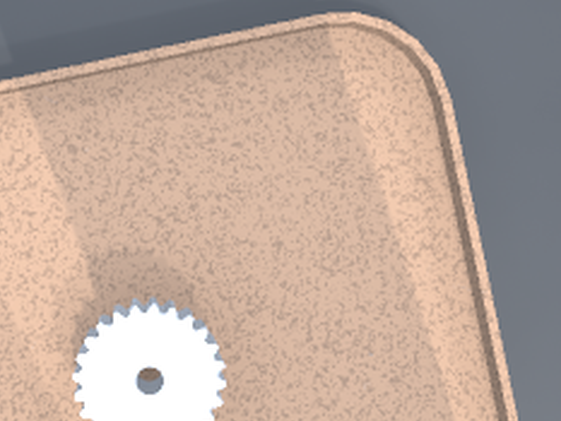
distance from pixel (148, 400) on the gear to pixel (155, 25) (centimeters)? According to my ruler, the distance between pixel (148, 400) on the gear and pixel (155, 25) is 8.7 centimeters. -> 8.7 centimeters.
